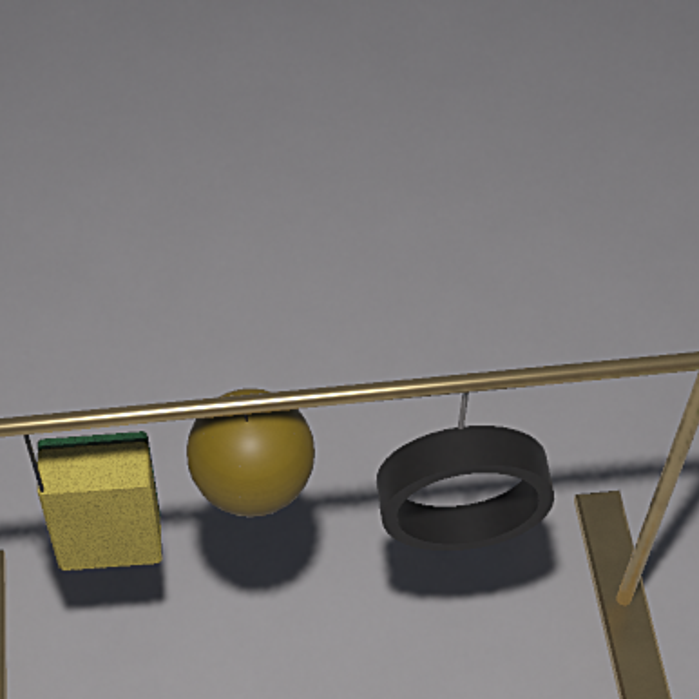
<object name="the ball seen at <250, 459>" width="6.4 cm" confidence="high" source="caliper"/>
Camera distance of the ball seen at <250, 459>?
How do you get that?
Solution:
Actual size = 6.4 cm, as given
Edge pixels: (190, 470), (314, 458)
Size in the image = sqrt((314 - 190)^2 + (470 - 458)^2) = 125 px
Focal length ≈ 1580 px
Distance from the camera = focal length * actual size / size in the image = 1580 * 6.4 / 125 = 80.9 cm
